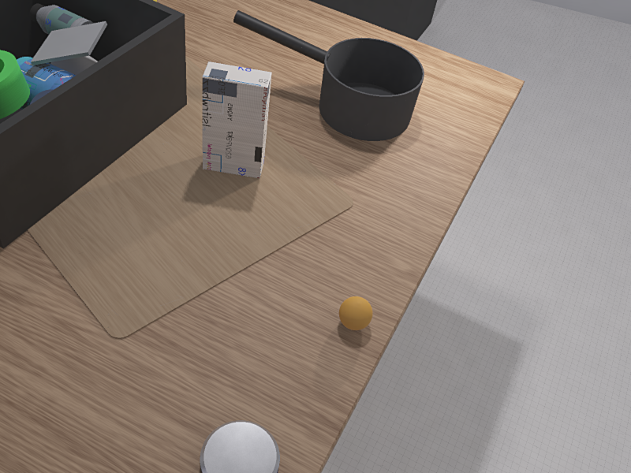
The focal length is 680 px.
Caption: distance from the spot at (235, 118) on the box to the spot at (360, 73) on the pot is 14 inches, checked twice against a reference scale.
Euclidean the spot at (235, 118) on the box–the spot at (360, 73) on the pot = 14 inches
